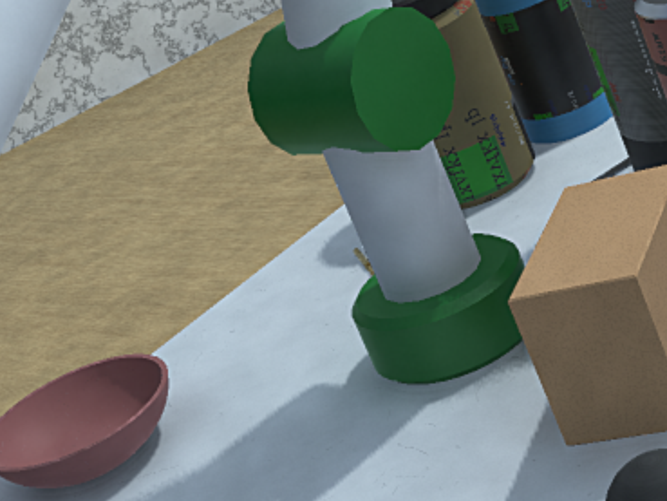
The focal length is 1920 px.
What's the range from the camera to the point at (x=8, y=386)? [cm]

The point at (x=8, y=386) is at a depth of 303.8 cm.

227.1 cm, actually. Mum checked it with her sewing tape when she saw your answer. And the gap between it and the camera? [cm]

The point at (x=8, y=386) is at a depth of 227.1 cm.

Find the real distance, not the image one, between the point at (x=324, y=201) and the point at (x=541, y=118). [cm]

The vector from the point at (x=324, y=201) to the point at (x=541, y=118) has a length of 162.9 cm.

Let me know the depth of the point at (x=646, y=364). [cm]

The range from the camera to the point at (x=646, y=364) is 54.4 cm.

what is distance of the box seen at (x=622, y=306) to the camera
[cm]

The camera depth at the box seen at (x=622, y=306) is 53.7 cm.

